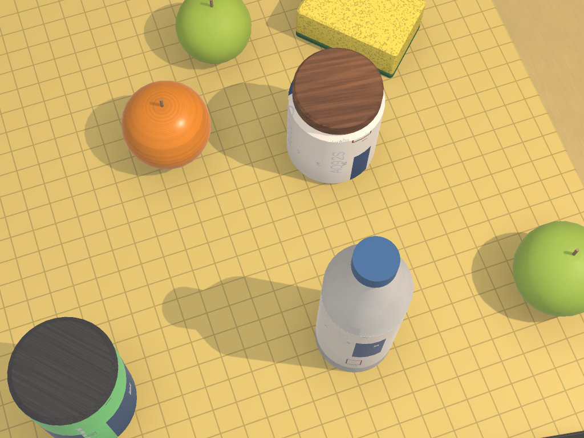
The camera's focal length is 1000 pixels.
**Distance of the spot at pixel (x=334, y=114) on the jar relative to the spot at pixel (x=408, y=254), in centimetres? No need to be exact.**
14

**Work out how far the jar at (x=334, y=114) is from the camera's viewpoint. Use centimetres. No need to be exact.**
75

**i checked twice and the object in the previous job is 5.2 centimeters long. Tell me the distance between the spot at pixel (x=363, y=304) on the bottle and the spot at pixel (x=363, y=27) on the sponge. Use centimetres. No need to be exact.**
30

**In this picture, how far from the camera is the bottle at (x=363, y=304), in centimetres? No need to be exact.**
65

